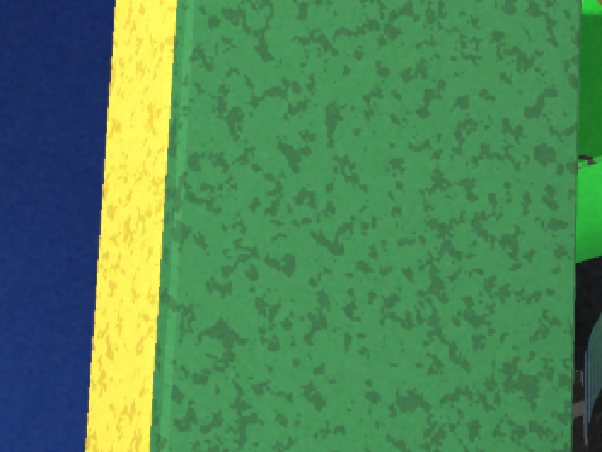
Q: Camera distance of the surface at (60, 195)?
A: Approximately 68 cm.
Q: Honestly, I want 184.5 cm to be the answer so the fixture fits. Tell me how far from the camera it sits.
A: Approximately 68 cm.
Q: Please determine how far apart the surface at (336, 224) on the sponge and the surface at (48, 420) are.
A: Approximately 17.4 cm.
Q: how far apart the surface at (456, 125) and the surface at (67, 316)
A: Approximately 17.6 cm.
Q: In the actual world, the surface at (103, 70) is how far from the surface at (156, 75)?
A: Approximately 19.5 cm.
